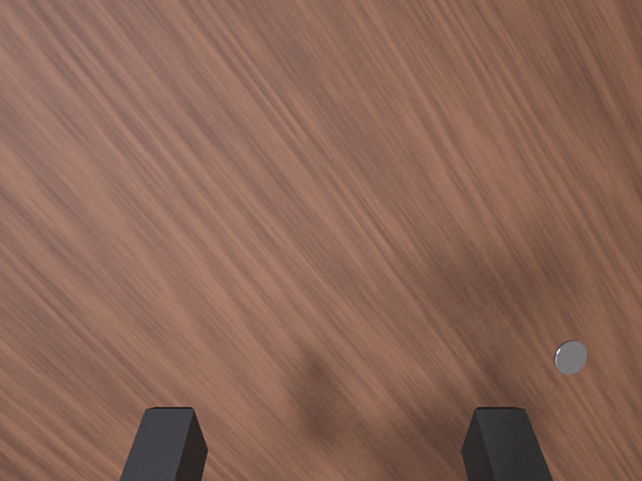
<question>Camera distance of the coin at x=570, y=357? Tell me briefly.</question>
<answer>It's about 25.1 centimeters away.</answer>
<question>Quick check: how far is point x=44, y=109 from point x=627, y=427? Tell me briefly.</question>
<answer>roughly 36 centimeters</answer>
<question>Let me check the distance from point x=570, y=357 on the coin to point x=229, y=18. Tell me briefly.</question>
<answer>approx 25.4 centimeters</answer>
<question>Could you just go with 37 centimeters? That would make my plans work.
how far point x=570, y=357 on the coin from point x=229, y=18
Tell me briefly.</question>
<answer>Approximately 25.4 centimeters.</answer>
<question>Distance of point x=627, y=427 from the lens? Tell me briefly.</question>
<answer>The camera is 26.9 centimeters from point x=627, y=427.</answer>
